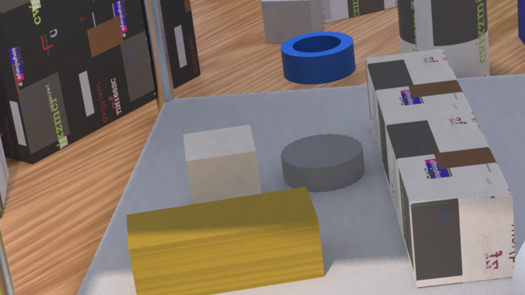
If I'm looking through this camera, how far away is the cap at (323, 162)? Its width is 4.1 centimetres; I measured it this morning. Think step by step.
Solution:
Actual size = 4.1 cm (as stated)
Endpoints: (282, 167), (363, 158)
Apparent size = √((363 - 282)² + (167 - 158)²) = 81 px
Focal length ≈ 1280 px
Distance = focal length · actual size / apparent size = 1280 · 4.1 / 81 = 64.8 cm
